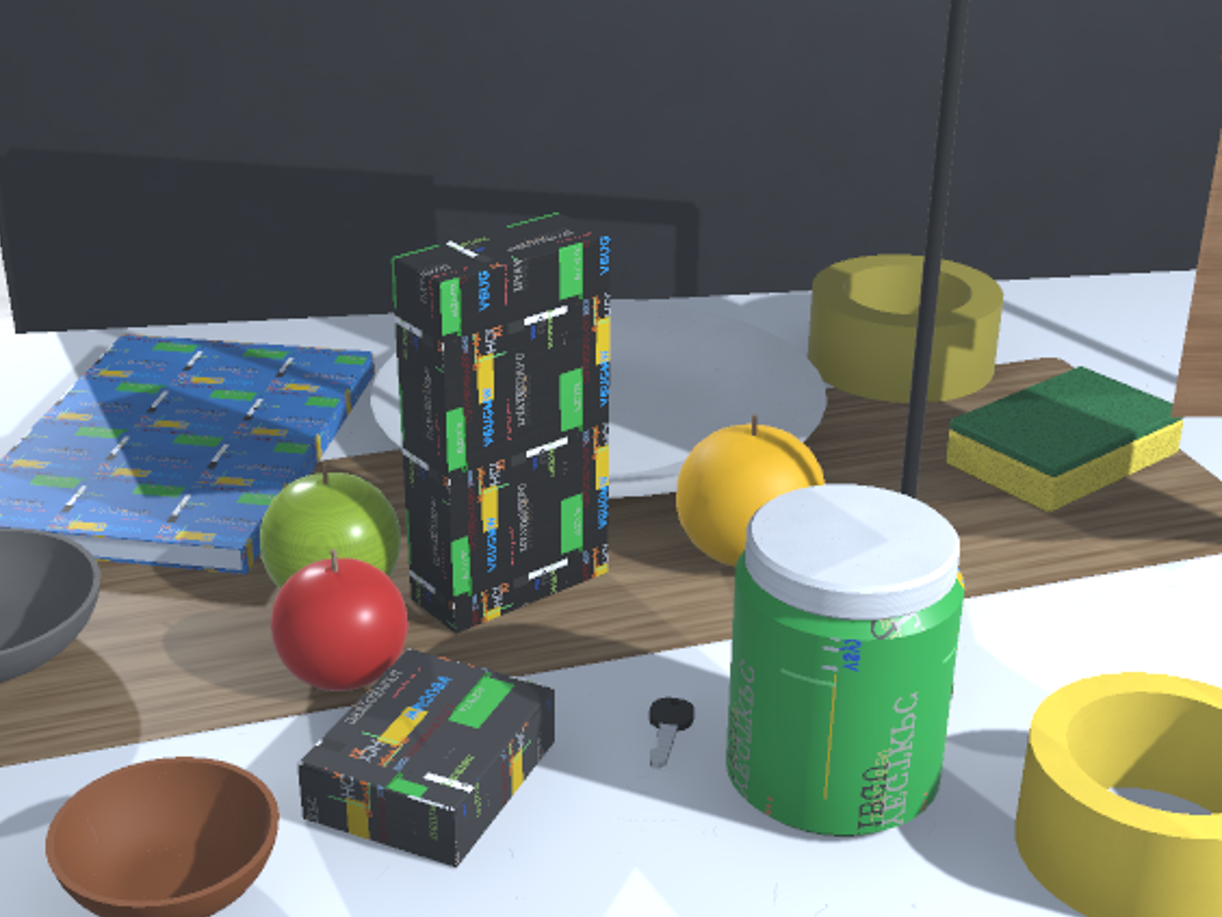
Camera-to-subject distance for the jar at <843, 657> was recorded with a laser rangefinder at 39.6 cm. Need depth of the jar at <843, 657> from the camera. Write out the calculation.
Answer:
Depth = 39.6 cm (from the question)
There's nothing to calculate: the depth is 39.6 cm.
